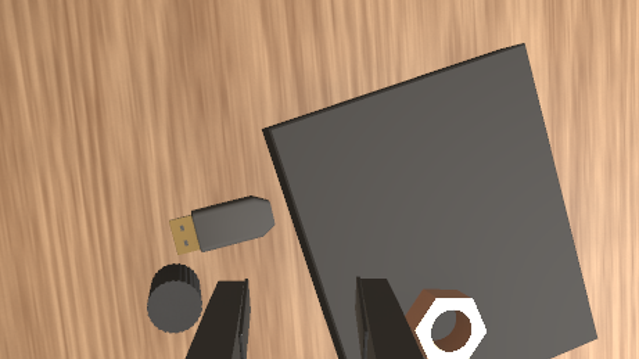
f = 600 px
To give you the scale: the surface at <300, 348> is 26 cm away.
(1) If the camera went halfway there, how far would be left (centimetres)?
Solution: 13 cm
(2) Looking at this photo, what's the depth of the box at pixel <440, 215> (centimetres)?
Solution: 24.6 cm
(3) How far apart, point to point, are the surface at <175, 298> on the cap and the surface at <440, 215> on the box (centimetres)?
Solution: 11 cm
